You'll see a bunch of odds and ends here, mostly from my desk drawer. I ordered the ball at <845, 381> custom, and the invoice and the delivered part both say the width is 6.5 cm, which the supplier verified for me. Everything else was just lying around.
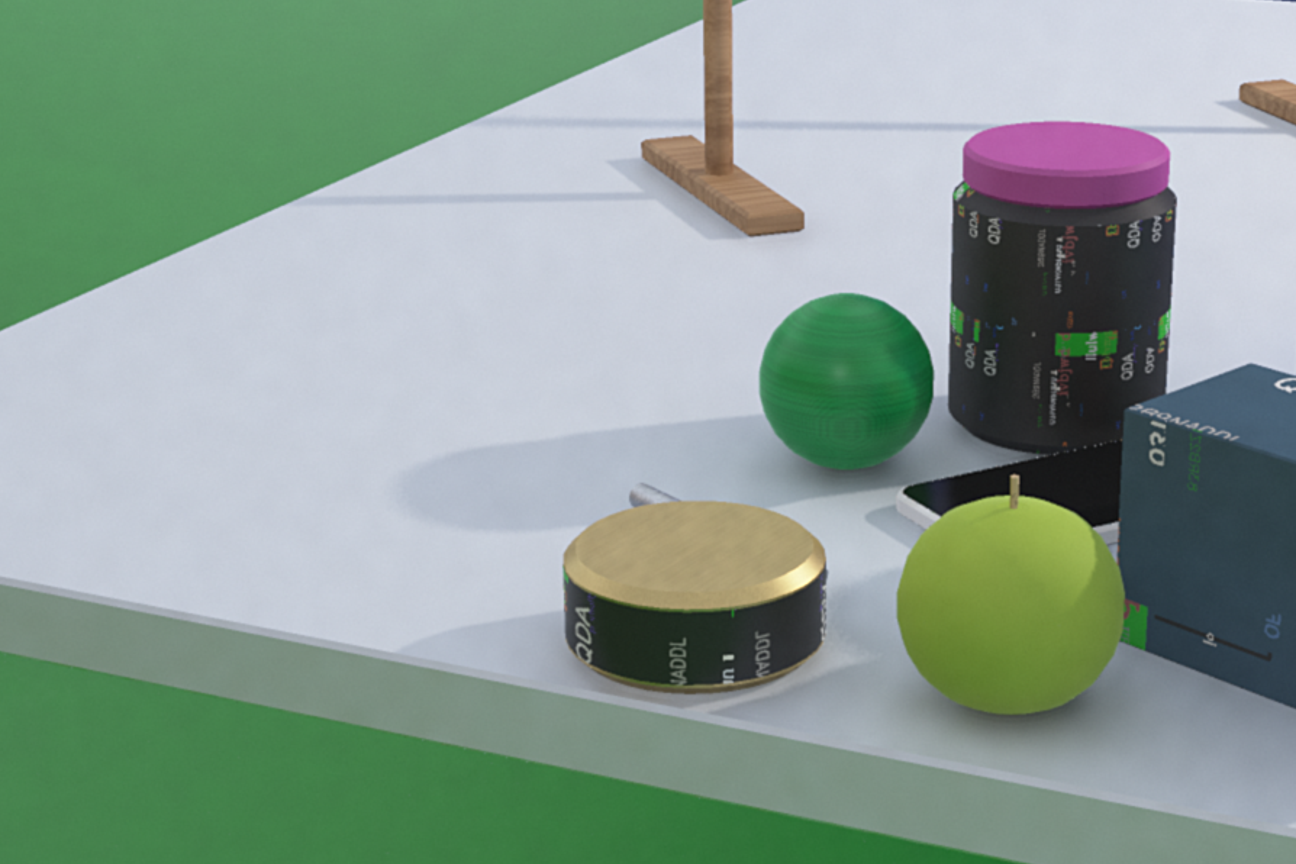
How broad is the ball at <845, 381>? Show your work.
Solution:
Real span ≈ 6.5 cm, as given
So the width is 6.5 cm.
